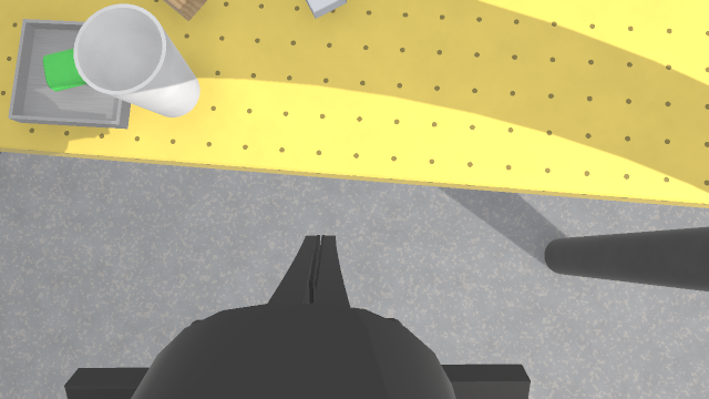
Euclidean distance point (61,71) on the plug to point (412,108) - 32 centimeters
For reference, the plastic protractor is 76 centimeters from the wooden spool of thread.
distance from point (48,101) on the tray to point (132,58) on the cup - 11 centimeters
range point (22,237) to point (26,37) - 102 centimeters
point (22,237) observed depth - 126 centimeters
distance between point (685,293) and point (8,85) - 138 centimeters
